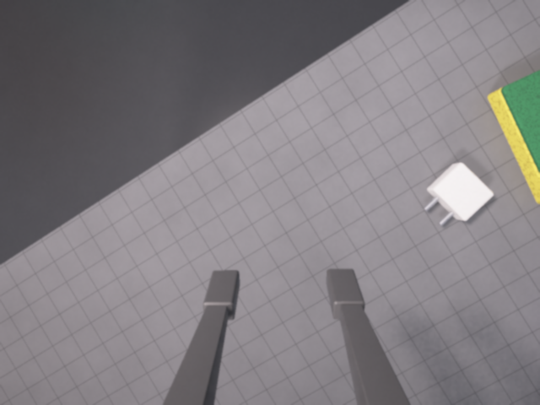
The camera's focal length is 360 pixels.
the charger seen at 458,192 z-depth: 31.8 centimetres
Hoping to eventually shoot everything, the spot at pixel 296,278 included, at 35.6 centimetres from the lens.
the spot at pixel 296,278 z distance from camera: 35.3 centimetres
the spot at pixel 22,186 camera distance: 111.4 centimetres
